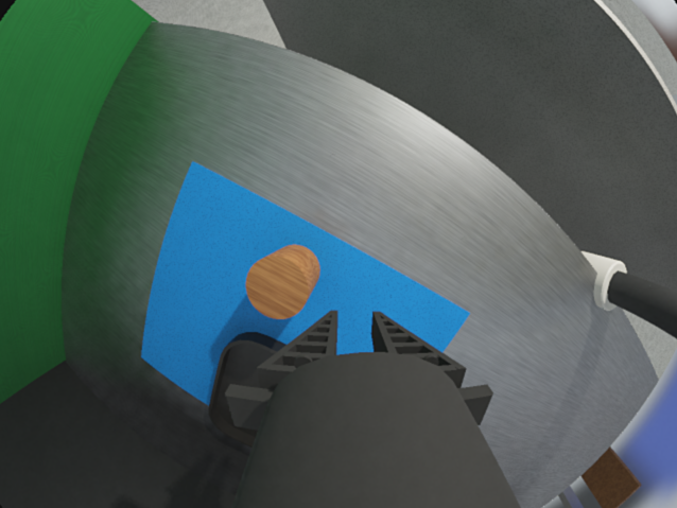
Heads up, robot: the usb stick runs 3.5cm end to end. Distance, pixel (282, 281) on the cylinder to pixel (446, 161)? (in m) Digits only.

0.233

